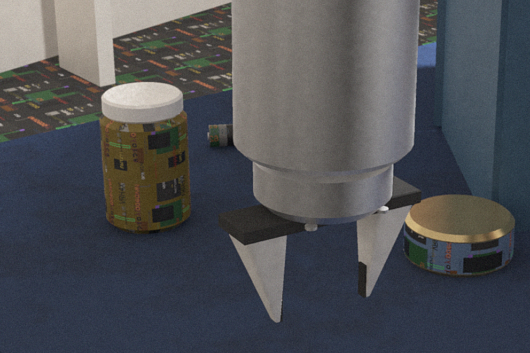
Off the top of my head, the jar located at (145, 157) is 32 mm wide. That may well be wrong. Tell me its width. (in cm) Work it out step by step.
Depth ~ 96.1 cm
Edges: (102, 159), (188, 156)
Size in the image = sqrt((188 - 102)**2 + (159 - 156)**2) = 86 px
Focal length ~ 1210 px
Real size = depth * size in the image / focal length = 96.1 * 86 / 1210 = 6.8 cm
